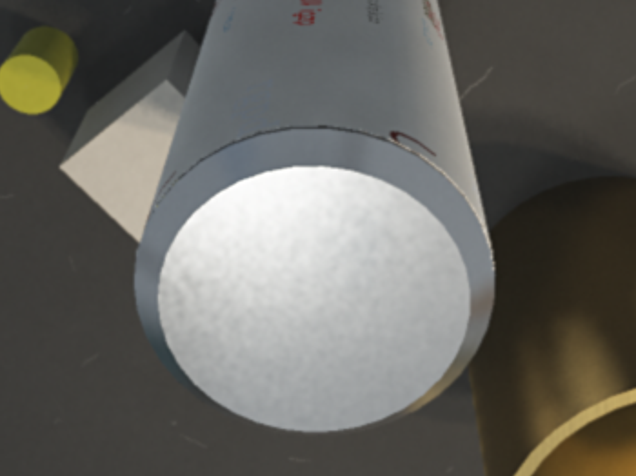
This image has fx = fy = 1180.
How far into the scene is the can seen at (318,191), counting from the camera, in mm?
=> It's about 163 millimeters away.
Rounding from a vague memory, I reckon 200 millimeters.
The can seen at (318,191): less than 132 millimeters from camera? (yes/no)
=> no
